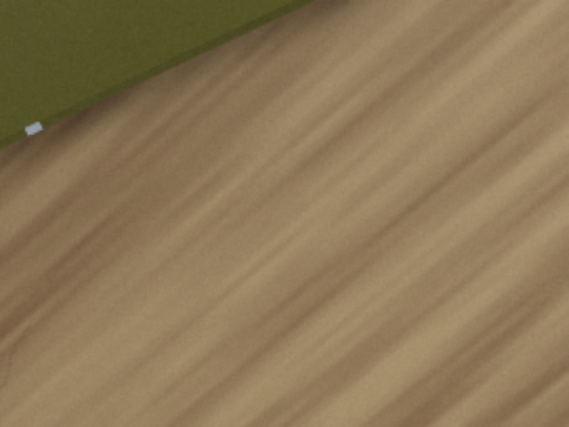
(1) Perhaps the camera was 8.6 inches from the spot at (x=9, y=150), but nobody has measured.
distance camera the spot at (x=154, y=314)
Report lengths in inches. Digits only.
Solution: 5.9
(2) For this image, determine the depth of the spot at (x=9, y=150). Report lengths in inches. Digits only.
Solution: 5.7
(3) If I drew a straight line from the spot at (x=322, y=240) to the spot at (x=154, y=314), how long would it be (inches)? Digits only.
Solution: 0.9
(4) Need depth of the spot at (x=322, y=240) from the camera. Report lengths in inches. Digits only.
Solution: 5.9
